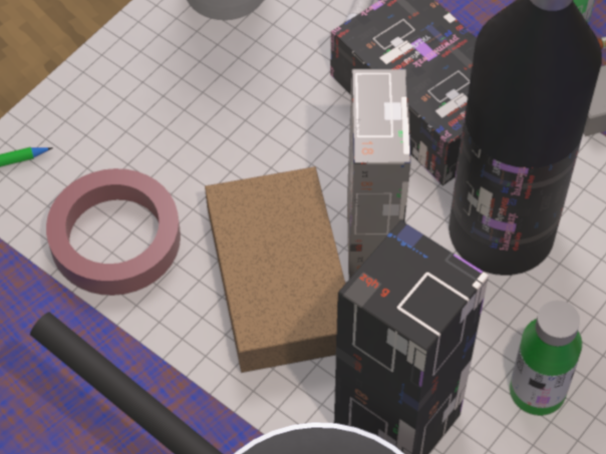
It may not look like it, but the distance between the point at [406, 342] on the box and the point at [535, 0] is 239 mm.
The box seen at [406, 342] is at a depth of 949 mm.
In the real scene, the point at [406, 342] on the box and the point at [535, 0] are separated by 239 mm, point to point.
